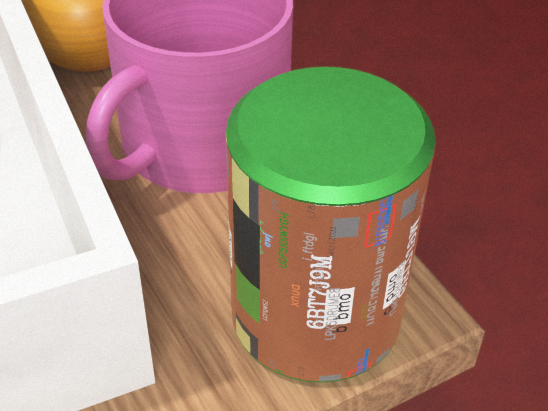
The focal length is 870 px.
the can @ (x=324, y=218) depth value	286 mm
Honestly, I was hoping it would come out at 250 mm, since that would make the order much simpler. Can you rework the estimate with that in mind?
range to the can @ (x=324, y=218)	286 mm
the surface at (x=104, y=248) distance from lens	308 mm
